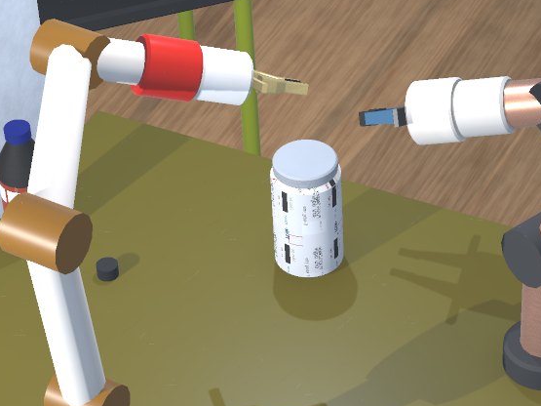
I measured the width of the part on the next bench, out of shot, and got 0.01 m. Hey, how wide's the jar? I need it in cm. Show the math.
Distance ≈ 243.0 cm
Opposite edges: (271, 210), (342, 207)
Apparent size = √((342 − 271)² + (210 − 207)²) = 71 px
Focal length ≈ 2180 px
Physical size = distance × apparent size ÷ focal length = 243.0 × 71 ÷ 2180 = 7.9 cm
